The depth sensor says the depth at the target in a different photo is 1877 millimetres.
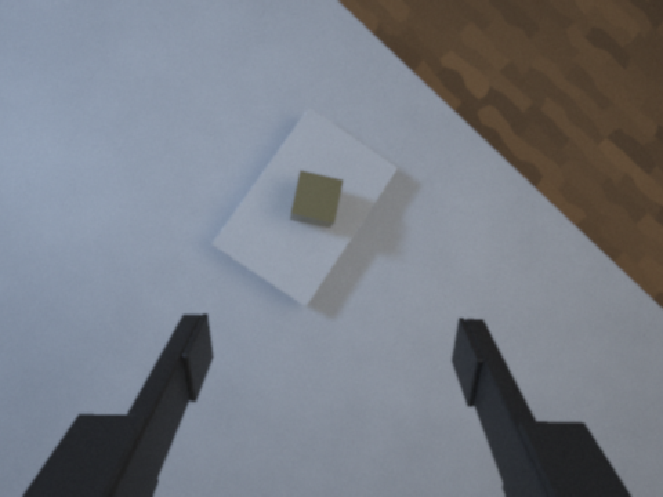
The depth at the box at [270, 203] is 356 millimetres.
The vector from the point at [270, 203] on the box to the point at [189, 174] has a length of 82 millimetres.
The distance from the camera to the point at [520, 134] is 1333 millimetres.
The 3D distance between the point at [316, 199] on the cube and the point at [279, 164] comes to 57 millimetres.
